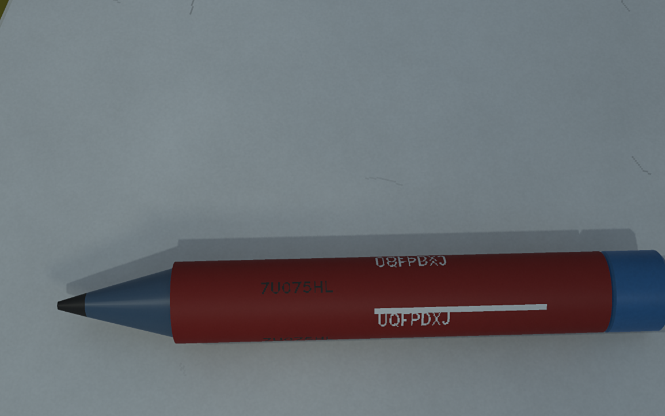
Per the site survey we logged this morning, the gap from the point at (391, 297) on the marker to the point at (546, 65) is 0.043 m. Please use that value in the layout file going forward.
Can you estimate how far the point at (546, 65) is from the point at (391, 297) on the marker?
The stated value is 0.043 m.

